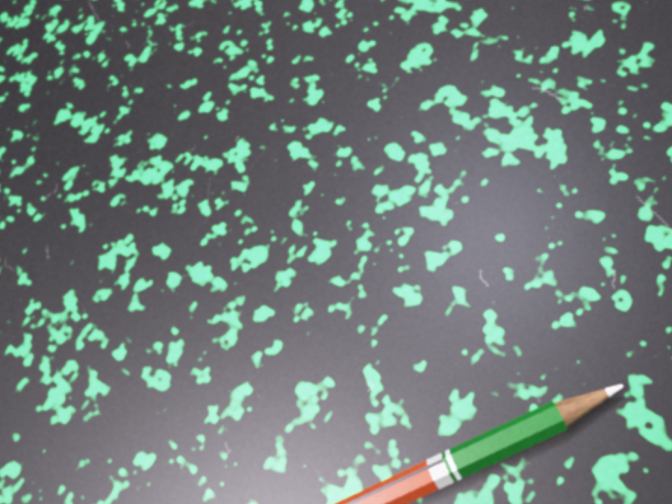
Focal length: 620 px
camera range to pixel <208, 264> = 19.7 cm
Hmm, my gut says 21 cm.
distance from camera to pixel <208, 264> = 19.7 cm
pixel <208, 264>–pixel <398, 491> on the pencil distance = 9.3 cm
